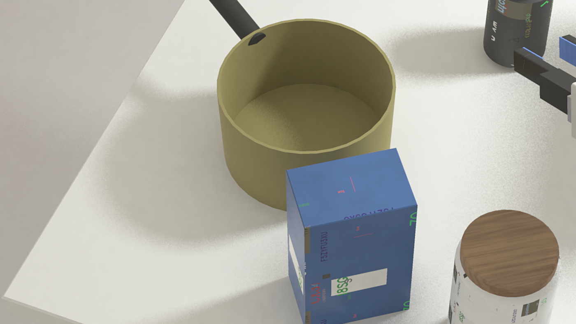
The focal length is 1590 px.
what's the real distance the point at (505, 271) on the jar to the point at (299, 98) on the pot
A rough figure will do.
0.4m

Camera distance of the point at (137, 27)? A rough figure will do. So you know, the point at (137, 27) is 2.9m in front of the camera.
2.9m

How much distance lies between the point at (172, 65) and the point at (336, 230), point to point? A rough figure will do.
0.4m

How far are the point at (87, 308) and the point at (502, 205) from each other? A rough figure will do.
0.4m

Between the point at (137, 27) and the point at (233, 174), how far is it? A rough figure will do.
1.3m

